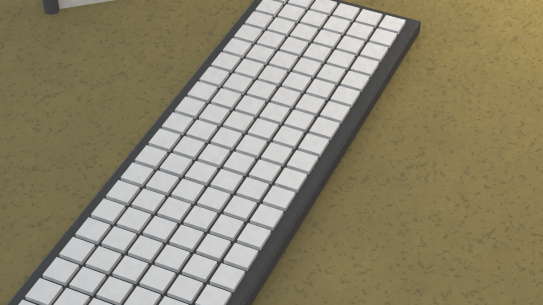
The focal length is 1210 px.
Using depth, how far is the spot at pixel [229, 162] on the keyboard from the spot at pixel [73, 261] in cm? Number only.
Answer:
12.9
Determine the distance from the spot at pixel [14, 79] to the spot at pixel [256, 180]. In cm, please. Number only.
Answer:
22
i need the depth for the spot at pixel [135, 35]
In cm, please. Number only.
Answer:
94.7
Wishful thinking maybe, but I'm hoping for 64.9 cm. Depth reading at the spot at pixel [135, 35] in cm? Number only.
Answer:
94.7
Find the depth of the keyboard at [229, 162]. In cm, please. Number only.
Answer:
81.4
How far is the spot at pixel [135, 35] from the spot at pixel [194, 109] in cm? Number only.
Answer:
12.2
